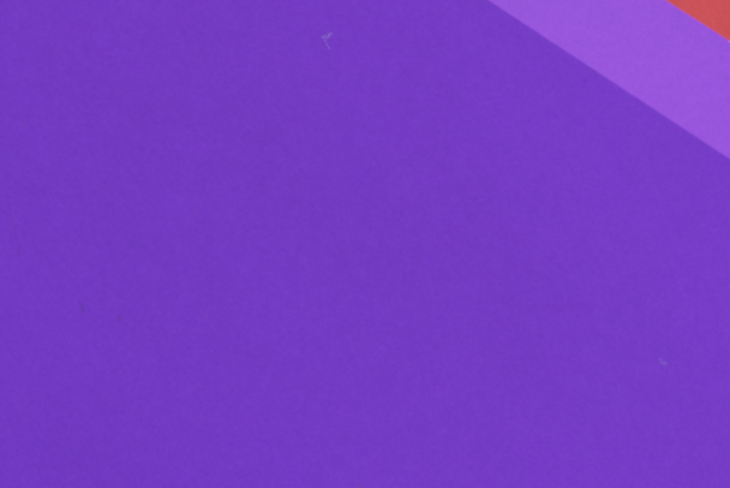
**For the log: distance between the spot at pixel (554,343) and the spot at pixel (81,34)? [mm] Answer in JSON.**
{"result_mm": 40}

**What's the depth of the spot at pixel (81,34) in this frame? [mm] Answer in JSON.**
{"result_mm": 265}

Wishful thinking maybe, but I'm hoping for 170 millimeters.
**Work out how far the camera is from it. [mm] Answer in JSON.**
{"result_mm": 265}

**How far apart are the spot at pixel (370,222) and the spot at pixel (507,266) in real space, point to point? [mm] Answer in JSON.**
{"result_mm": 12}

